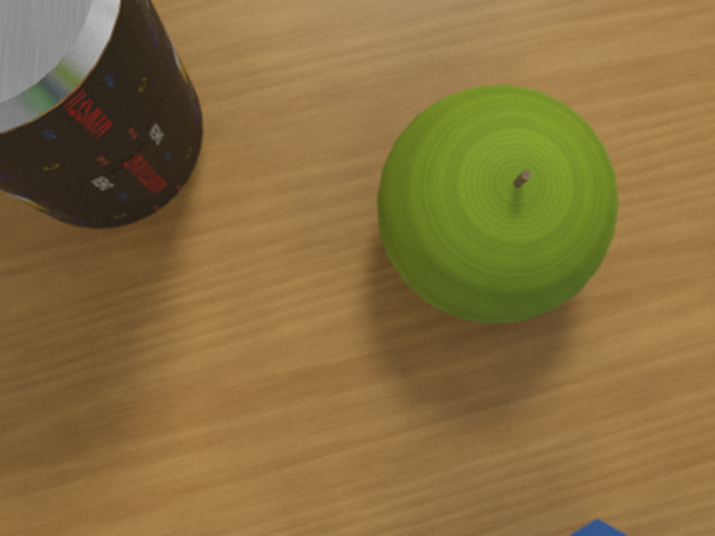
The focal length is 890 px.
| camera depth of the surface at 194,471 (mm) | 284 |
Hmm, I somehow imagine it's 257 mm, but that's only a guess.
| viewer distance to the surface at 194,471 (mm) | 284 |
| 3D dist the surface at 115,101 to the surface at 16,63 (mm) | 28 |
